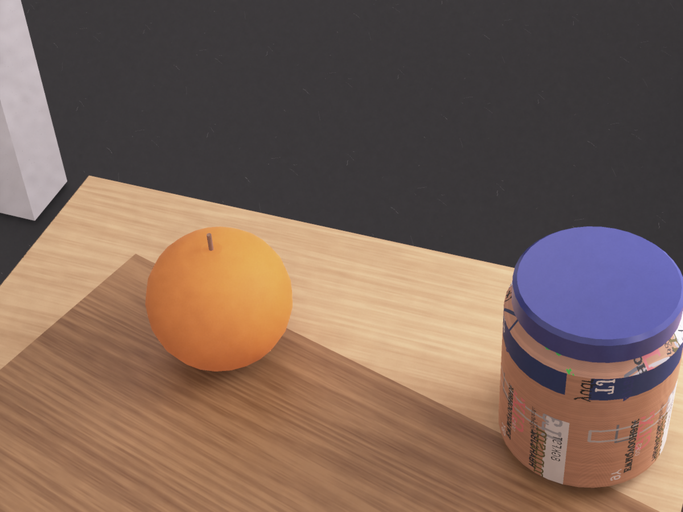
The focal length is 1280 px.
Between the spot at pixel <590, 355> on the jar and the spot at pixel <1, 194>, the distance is 173.6 cm.
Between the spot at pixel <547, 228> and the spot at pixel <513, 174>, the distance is 14.7 cm.
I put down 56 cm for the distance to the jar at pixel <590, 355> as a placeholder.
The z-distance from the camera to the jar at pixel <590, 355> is 56.5 cm.
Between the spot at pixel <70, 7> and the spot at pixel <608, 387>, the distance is 228 cm.
